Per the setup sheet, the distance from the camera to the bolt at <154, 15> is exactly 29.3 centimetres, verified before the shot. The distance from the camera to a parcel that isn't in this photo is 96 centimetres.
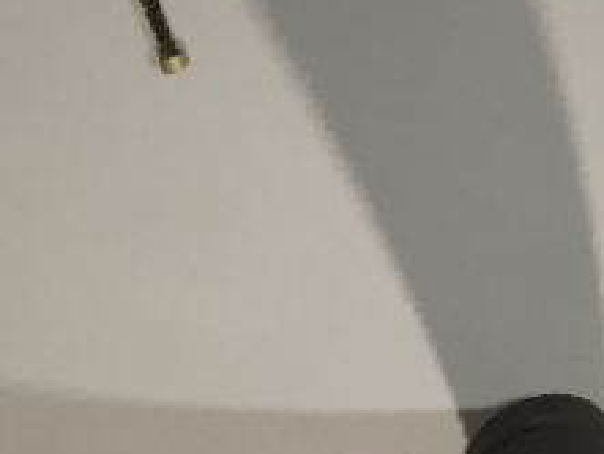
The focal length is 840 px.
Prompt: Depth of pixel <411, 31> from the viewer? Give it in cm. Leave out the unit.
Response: 30.7

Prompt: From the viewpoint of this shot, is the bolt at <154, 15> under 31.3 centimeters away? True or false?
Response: True.

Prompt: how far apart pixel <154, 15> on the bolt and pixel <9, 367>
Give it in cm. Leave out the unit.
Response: 18

